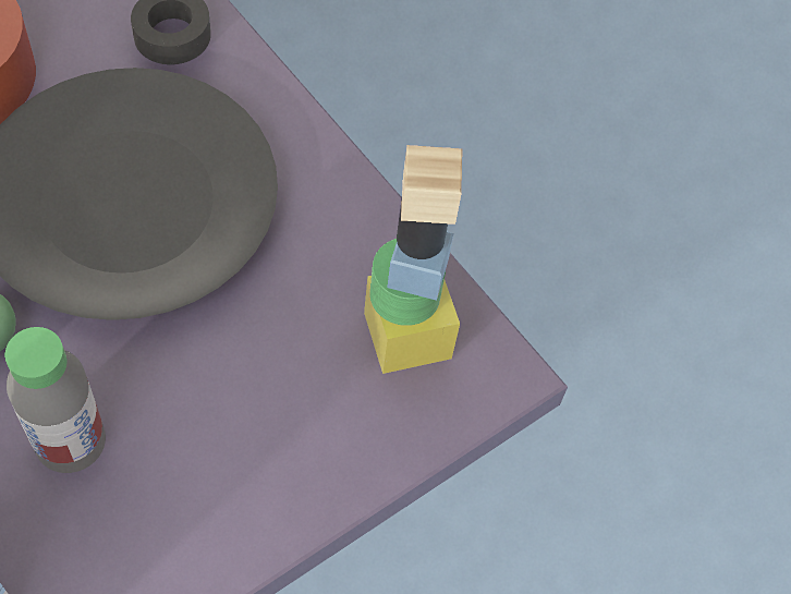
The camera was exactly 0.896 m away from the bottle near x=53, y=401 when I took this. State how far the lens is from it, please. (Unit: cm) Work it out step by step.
Distance from the camera = 89.6 cm (given)
Answer: 89.6 cm
